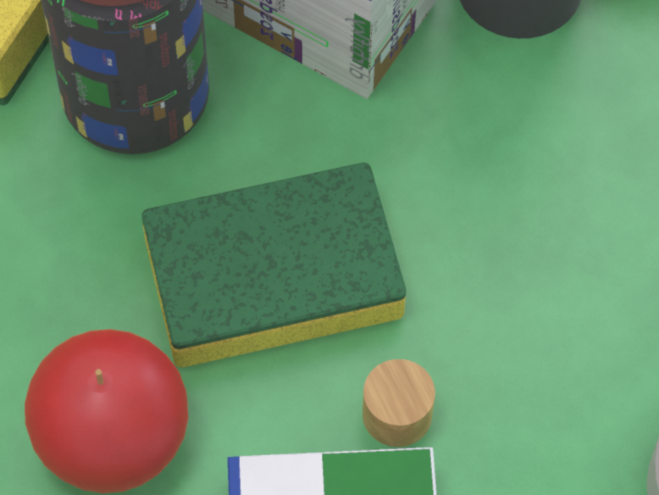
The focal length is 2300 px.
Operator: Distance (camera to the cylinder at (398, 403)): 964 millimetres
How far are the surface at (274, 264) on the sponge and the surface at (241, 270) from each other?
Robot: 14 millimetres
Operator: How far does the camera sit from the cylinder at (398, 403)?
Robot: 964 millimetres
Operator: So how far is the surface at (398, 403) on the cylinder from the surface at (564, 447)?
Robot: 77 millimetres
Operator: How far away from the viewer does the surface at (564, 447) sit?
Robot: 983 millimetres
